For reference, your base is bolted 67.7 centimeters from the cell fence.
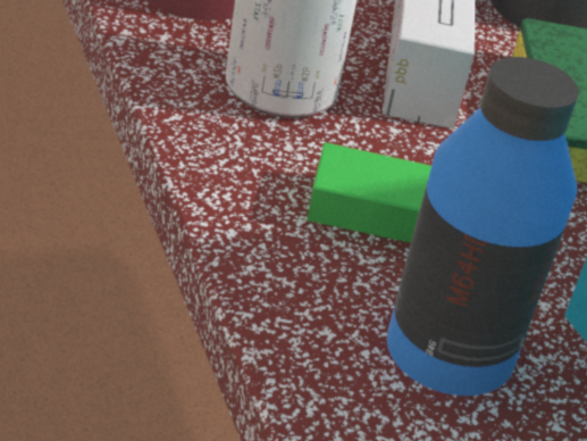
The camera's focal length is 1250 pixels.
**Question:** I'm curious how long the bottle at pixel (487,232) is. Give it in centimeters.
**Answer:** 12.6 centimeters

